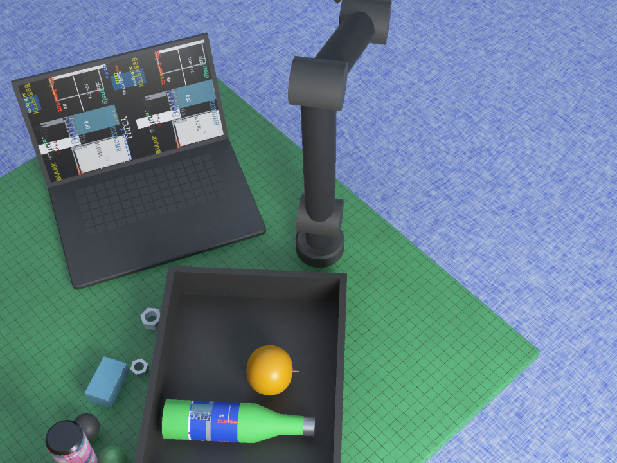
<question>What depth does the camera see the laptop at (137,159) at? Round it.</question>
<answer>169 centimeters</answer>
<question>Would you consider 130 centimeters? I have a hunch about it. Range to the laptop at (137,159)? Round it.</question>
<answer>169 centimeters</answer>
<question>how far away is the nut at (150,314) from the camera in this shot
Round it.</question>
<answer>150 centimeters</answer>
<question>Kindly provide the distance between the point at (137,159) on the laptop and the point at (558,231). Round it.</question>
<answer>125 centimeters</answer>
